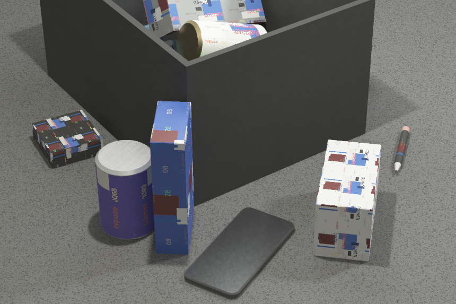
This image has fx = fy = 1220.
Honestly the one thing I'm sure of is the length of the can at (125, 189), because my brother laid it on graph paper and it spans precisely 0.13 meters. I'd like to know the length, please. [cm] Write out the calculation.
Actual span = 13.0 cm, as given
No estimate is needed, so the answer is 13.0 cm.
